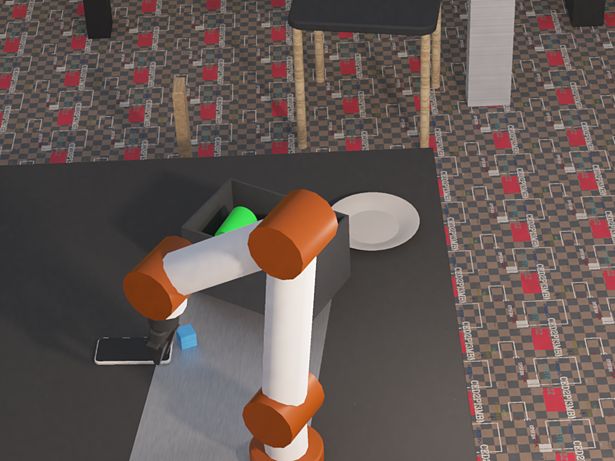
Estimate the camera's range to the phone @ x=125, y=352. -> 3.39 m
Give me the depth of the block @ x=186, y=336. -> 3.39 m
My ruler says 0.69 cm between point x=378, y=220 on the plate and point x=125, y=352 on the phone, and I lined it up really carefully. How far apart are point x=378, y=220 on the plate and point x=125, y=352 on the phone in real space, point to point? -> I think there's been a mix-up: it looks like 0.69 m, not 0.69 cm.
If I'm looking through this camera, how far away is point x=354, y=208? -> 3.75 m
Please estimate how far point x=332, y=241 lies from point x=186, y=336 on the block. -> 0.37 m
